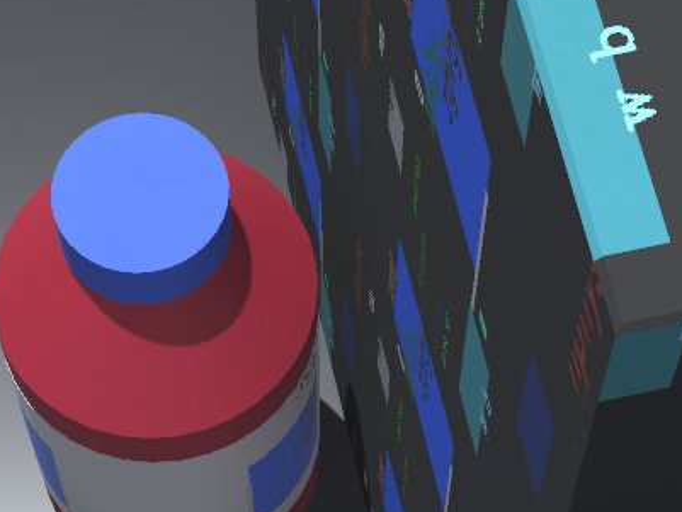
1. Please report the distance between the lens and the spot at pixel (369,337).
0.44 m
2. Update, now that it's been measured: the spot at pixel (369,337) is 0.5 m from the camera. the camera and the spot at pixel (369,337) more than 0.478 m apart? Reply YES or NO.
YES
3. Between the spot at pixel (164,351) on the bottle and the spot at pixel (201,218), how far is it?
0.032 m
